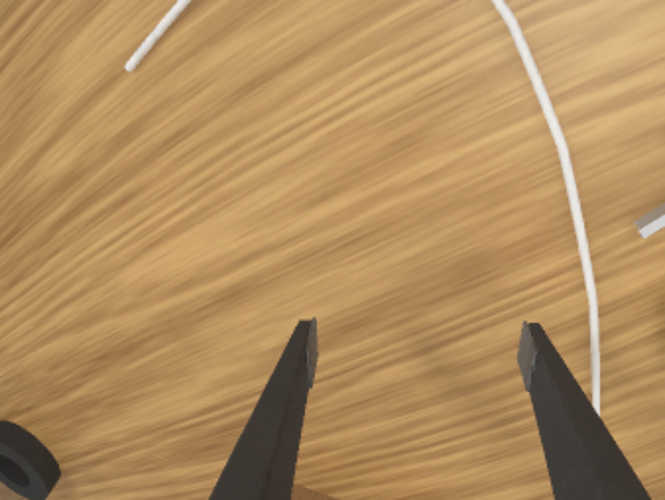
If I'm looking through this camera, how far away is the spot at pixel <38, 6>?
19.1 cm

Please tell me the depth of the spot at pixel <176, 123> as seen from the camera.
20.2 cm

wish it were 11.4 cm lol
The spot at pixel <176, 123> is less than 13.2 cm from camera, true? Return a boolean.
false

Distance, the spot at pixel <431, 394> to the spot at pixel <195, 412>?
12.2 cm

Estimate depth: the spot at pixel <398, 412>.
24.5 cm

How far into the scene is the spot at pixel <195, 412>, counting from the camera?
27.3 cm

